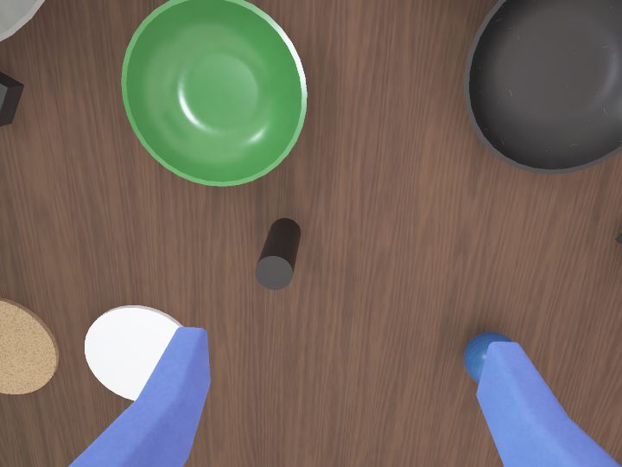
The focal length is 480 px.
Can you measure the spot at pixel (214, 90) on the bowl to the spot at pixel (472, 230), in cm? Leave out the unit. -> 19.8
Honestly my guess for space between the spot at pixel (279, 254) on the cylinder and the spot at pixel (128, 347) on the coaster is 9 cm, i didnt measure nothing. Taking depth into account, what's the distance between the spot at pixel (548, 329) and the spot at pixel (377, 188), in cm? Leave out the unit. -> 17.1
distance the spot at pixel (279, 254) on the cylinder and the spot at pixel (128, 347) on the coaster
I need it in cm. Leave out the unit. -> 18
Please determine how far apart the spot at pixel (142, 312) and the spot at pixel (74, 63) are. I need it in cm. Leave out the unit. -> 18.2
